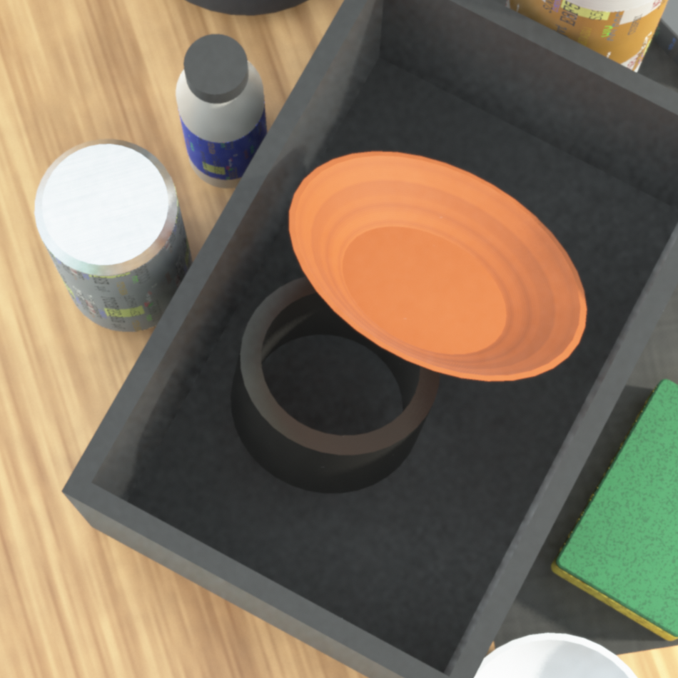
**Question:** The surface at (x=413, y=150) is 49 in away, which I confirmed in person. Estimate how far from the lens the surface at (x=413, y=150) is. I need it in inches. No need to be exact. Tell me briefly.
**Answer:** 49 in from the camera.

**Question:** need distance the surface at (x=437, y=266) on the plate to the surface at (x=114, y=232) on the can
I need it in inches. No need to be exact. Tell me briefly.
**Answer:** It comes to 7 in.

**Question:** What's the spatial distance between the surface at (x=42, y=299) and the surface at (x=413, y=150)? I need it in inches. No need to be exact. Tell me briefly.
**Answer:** I get 10 in.

